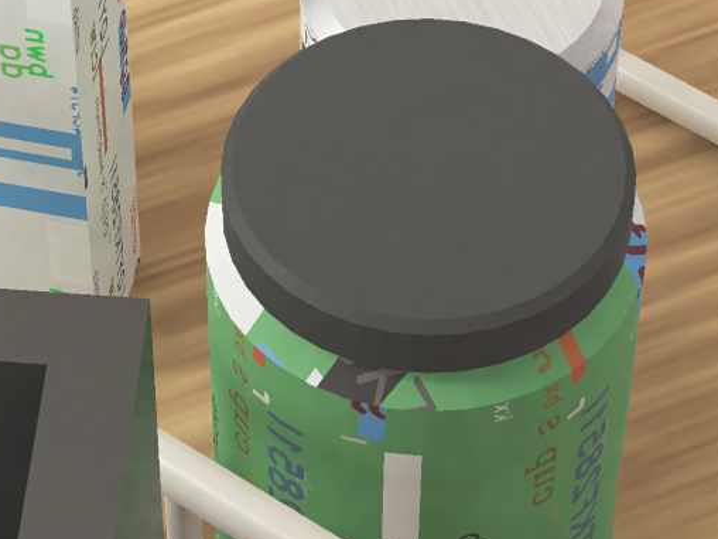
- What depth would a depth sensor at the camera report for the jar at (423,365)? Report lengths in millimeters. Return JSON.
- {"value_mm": 625}
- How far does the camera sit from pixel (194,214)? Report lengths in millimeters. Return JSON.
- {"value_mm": 832}
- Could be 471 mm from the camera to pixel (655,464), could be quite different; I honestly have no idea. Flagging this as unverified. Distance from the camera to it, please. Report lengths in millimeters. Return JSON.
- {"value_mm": 788}
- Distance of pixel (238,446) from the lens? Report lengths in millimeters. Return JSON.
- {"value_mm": 672}
